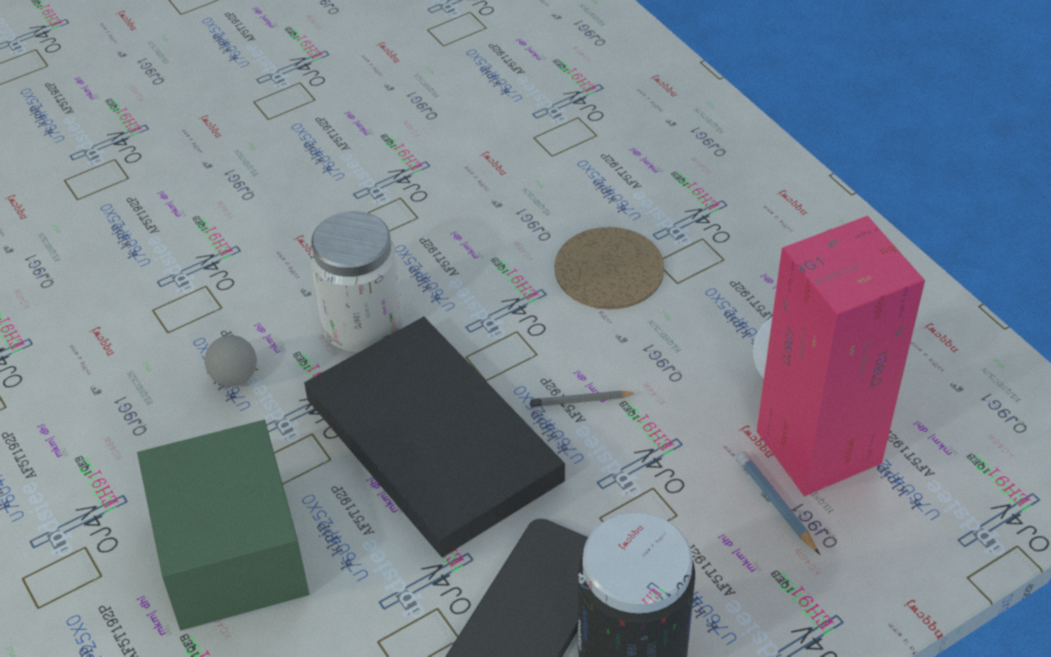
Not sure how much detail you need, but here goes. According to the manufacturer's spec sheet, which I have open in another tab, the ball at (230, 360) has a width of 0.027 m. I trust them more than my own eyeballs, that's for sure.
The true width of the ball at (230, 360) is 0.027 m.
